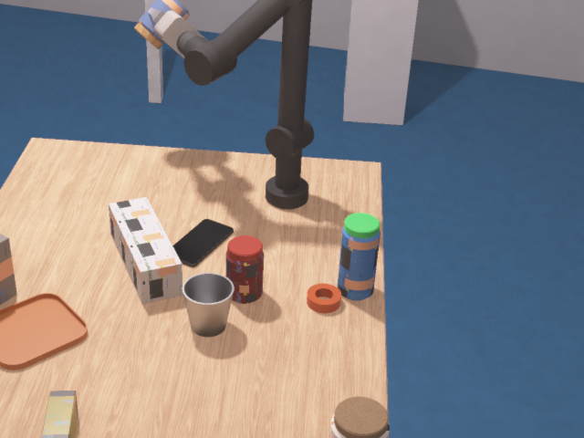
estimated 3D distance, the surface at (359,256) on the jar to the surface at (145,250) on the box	37 centimetres.
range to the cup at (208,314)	154 centimetres.
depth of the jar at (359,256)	162 centimetres.
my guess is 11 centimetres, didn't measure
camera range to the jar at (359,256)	162 centimetres.
